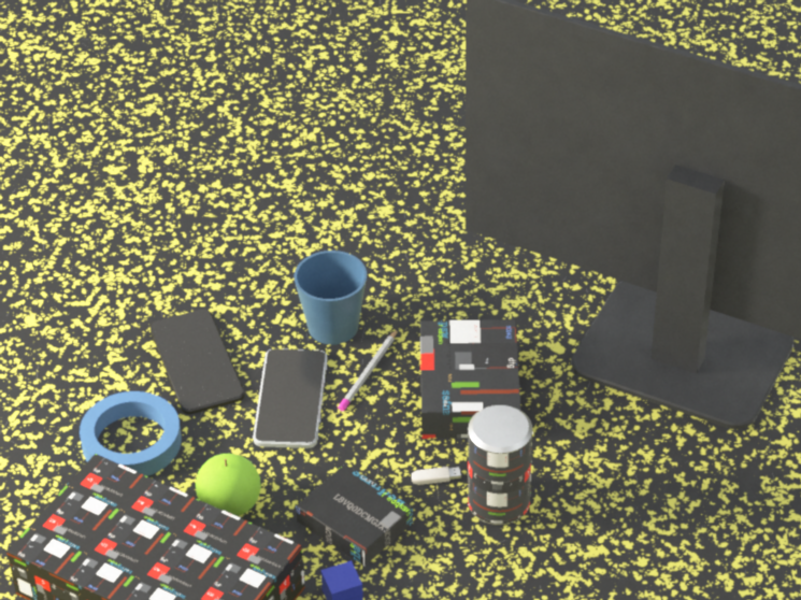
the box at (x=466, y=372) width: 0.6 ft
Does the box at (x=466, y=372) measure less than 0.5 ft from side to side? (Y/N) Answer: N.
